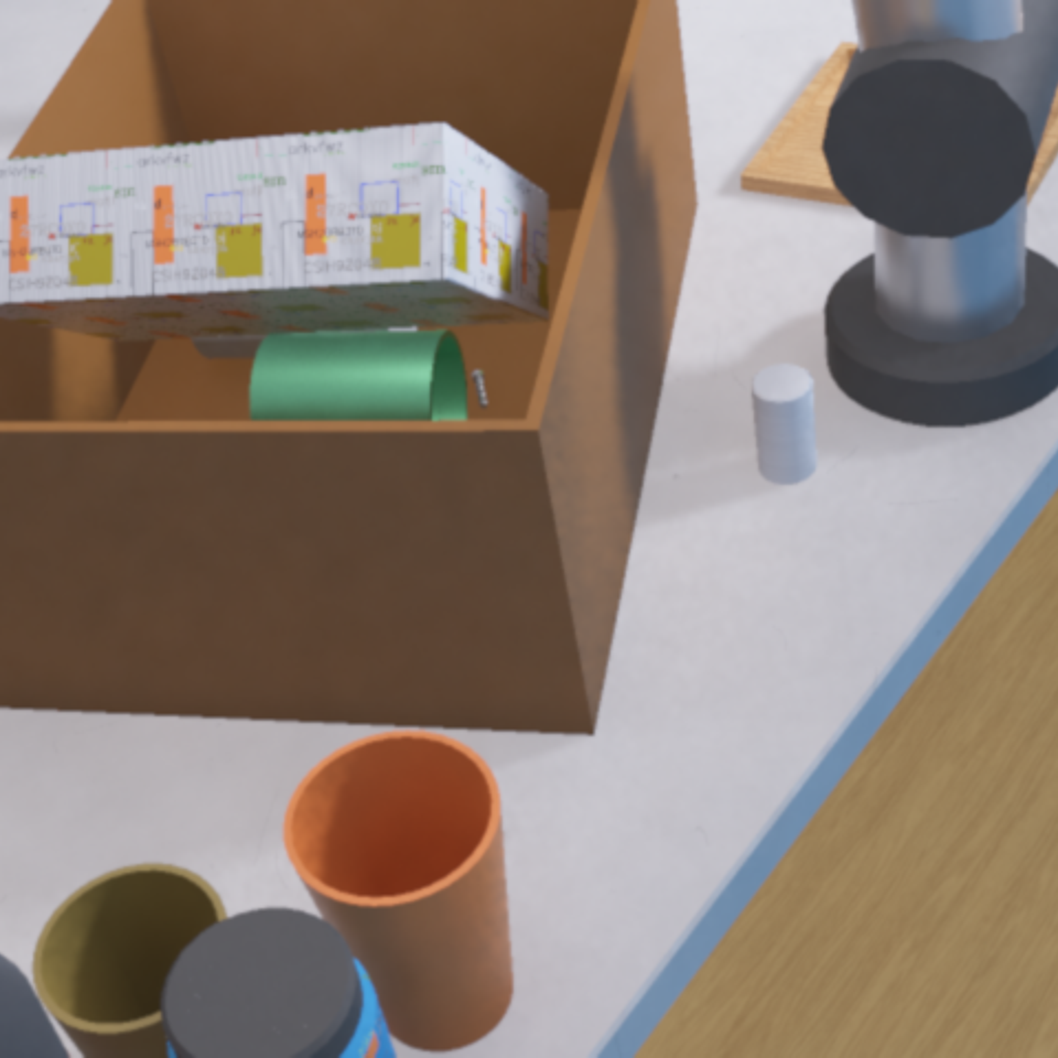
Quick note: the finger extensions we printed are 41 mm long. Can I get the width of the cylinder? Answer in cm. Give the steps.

Depth ≈ 88.4 cm
Endpoints: (754, 426), (813, 422)
Size in pixels = sqrt((813 - 754)^2 + (426 - 422)^2) = 59 px
Focal length ≈ 1910 px
Physical size = depth * size in pixels / focal length = 88.4 * 59 / 1910 = 2.7 cm
